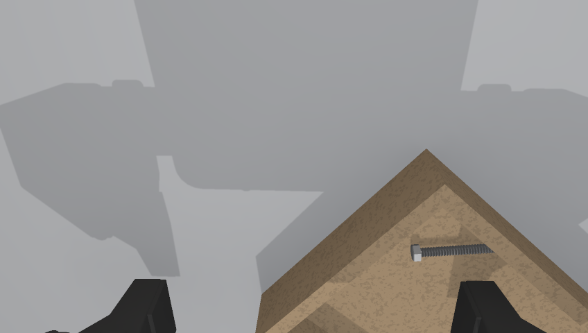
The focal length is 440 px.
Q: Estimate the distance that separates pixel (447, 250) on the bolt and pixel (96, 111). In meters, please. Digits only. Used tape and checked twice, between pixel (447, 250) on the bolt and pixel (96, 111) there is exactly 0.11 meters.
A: 0.11
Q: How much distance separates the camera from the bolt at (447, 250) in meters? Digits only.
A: 0.131
